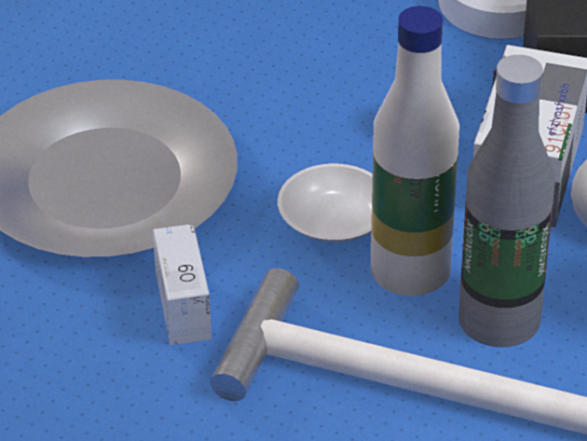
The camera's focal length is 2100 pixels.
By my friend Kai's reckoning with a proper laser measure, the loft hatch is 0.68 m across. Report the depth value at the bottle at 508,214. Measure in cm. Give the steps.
True size ≈ 5.8 cm
Edges: (466, 198), (552, 203)
Size in pixels = √((552 - 466)² + (203 - 198)²) = 86 px
Depth = focal length · true size / size in pixels = 2100 · 5.8 / 86 = 141.6 cm
